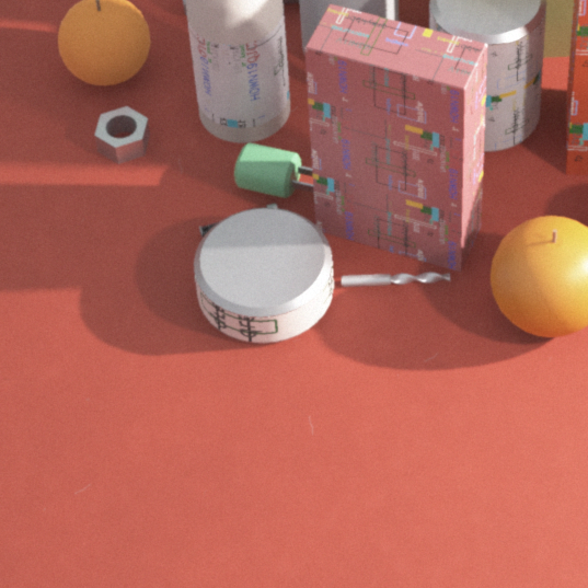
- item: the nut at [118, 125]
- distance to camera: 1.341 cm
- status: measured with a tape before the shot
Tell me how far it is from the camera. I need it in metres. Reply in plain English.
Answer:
About 1.341 meters, going by the photo. Is 1.341 cm a typo?
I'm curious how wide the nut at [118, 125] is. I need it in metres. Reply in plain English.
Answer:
Somewhere near 0.035 meters.
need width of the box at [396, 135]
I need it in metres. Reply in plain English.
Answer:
0.105 meters, roughly.
